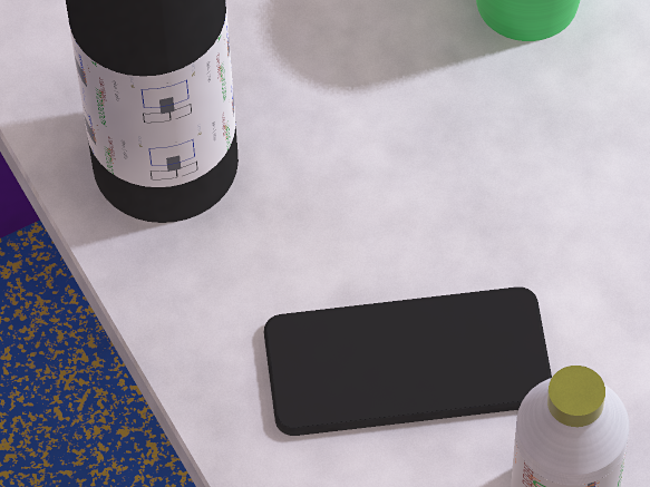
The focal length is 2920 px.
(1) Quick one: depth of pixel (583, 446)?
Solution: 1.54 m
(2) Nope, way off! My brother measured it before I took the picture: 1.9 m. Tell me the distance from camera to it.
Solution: 1.9 m
